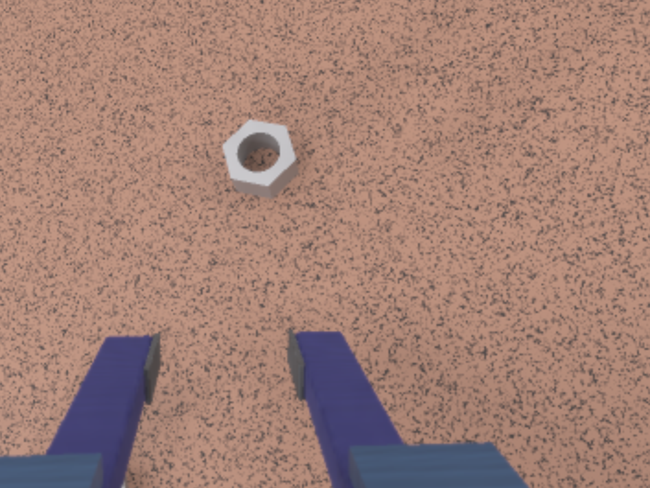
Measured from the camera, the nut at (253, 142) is 21.2 centimetres away.
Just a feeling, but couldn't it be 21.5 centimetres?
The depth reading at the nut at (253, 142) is 21.2 centimetres.
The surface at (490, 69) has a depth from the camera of 22.5 centimetres.
